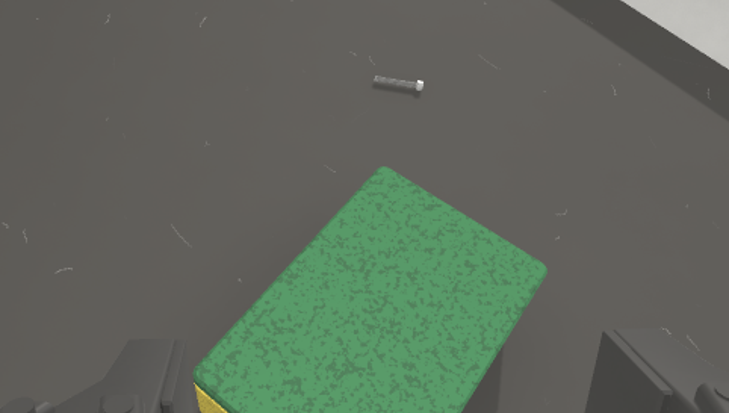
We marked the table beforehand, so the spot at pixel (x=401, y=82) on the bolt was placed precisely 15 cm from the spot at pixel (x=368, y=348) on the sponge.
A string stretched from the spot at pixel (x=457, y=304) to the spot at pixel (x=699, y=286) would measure 12 cm.
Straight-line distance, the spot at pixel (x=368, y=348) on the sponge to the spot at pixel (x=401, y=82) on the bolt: 15 cm.
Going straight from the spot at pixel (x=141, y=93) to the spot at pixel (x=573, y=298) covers 20 cm.
